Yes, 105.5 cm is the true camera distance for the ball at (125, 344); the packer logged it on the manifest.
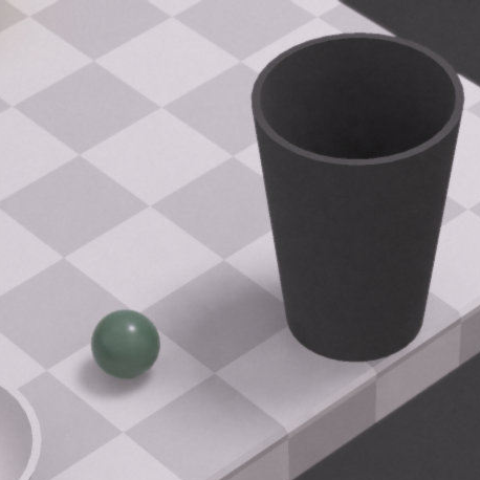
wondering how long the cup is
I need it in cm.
14
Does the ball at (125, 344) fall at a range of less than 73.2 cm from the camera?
No
